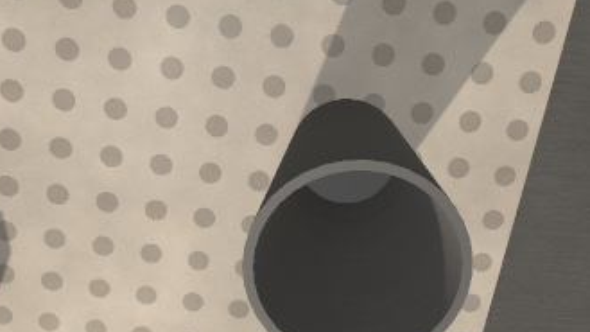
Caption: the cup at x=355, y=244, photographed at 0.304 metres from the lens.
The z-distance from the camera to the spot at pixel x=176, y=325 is 0.361 metres.
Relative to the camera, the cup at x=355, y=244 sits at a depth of 0.304 metres.
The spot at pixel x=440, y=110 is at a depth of 0.328 metres.
